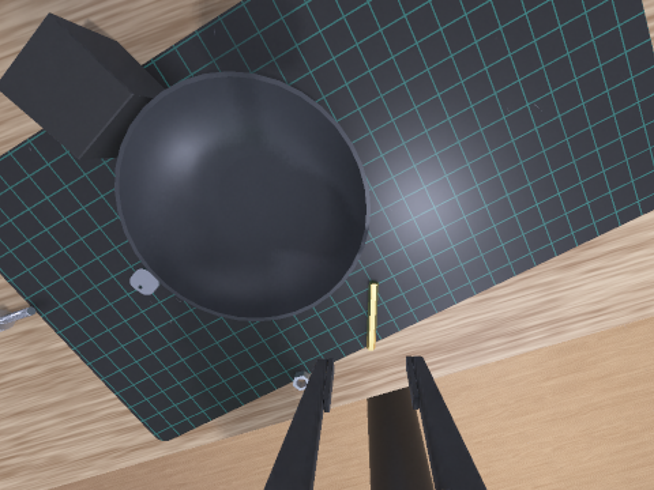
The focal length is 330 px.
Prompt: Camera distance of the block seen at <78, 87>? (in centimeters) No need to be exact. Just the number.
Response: 22

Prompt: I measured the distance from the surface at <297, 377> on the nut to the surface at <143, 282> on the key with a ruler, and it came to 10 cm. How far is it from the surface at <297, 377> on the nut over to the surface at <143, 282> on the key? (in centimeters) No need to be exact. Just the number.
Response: 10

